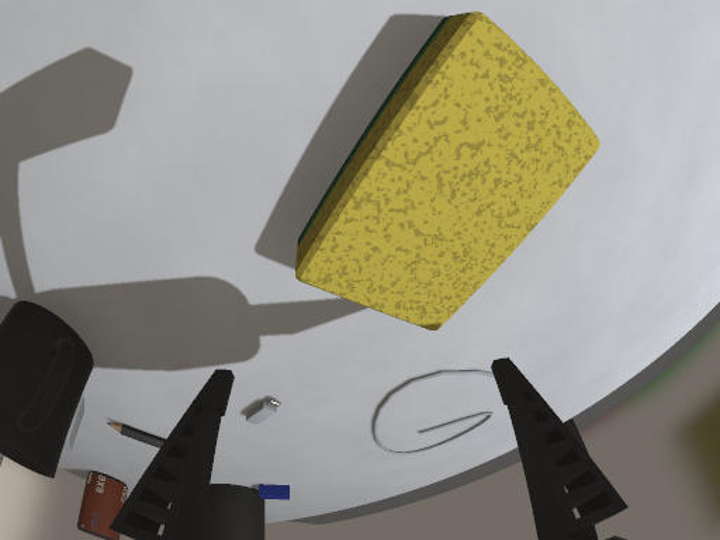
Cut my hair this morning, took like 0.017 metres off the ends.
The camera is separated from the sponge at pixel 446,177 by 0.096 metres.
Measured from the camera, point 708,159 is 0.121 metres away.
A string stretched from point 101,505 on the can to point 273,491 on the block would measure 0.304 metres.
